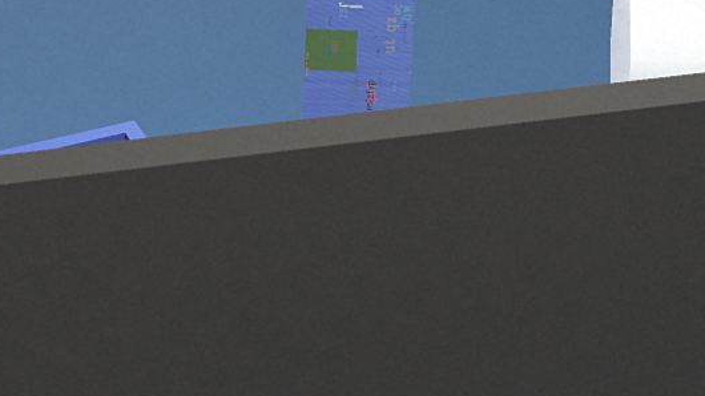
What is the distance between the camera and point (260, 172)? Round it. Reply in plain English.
Estimated at 1.3 metres.
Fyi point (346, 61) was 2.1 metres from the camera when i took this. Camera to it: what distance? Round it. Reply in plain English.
It's 2.1 metres, as stated.
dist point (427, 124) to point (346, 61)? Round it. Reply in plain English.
0.8 metres
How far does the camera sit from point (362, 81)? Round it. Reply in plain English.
2.1 metres from the camera.
